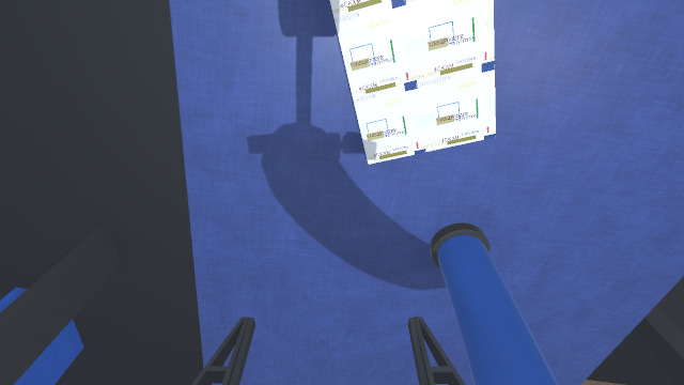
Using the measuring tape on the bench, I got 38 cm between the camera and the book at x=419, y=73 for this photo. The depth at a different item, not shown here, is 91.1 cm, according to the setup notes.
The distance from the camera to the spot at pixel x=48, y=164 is 160.2 cm.
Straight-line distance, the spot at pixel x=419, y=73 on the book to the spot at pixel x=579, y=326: 61.2 cm.
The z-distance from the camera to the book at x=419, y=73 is 38 cm.
